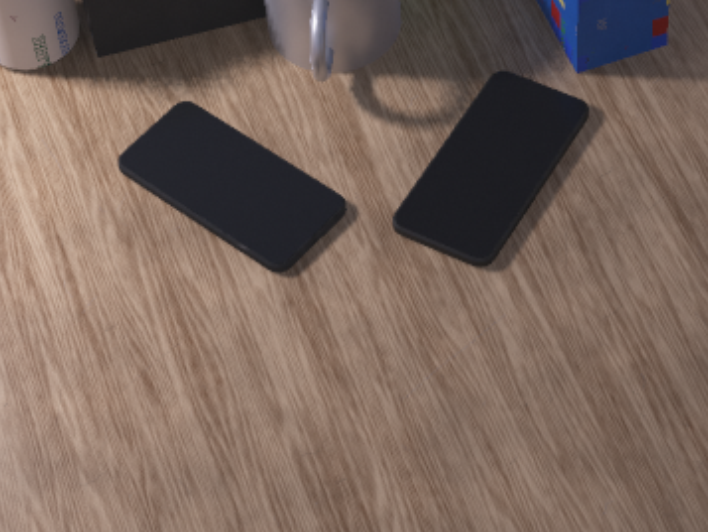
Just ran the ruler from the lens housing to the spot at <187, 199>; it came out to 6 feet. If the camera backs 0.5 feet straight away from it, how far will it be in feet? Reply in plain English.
It works out to 6.5 feet.
